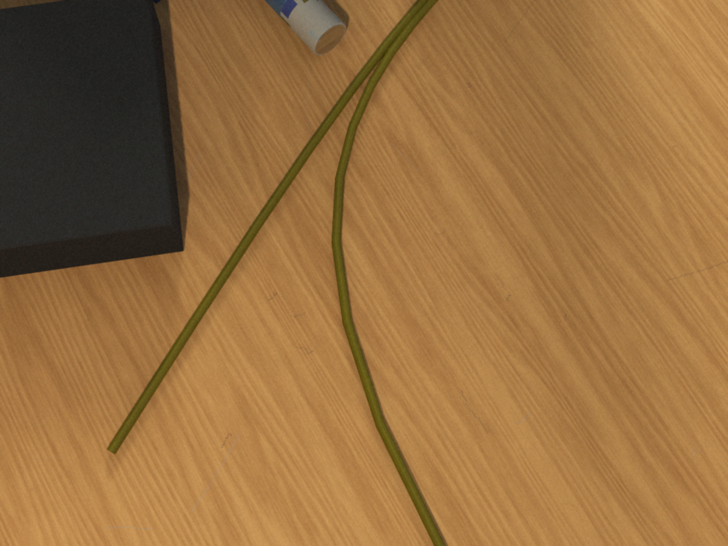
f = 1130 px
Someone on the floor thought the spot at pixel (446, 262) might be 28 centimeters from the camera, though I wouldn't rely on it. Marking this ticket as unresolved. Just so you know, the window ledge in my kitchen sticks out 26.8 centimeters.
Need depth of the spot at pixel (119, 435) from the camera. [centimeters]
50.2 centimetres, roughly.
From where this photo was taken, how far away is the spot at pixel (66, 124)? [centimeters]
Depth: 52.6 centimetres.
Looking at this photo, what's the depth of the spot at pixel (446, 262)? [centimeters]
Approximately 53.5 centimetres.
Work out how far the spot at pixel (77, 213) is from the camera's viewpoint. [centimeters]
51 centimetres.
